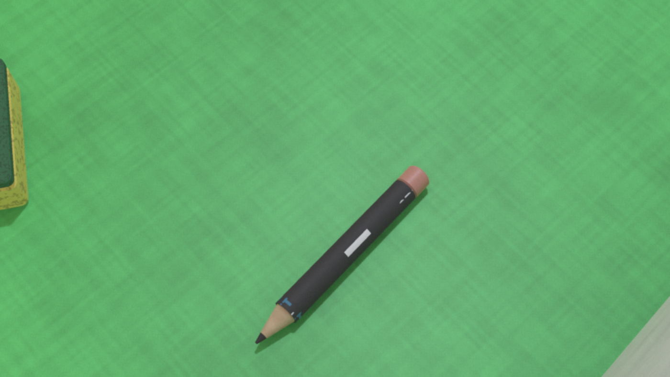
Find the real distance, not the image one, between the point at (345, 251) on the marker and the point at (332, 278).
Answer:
1.3 cm.
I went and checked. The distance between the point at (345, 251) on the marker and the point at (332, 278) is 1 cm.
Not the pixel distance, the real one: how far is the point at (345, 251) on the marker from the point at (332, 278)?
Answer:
1 cm.
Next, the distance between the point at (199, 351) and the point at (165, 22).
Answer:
13.4 cm.
